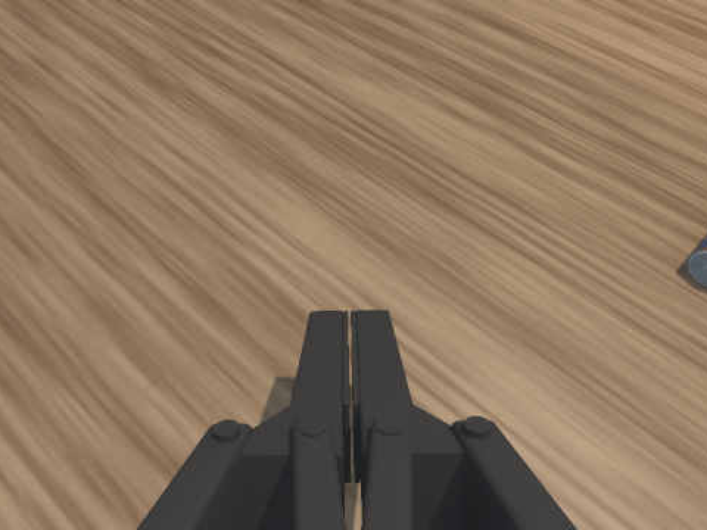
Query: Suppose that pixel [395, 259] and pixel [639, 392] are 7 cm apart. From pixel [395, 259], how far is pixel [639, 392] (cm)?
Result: 7
